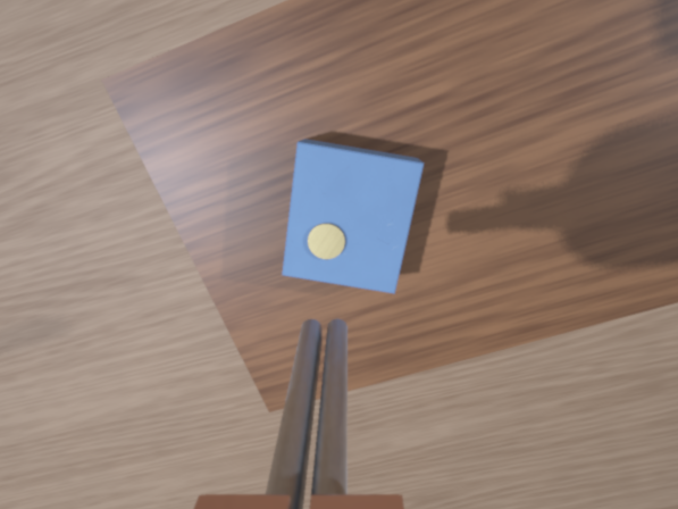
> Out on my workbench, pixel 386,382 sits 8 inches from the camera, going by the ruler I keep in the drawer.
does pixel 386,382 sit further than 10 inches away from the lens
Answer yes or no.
no
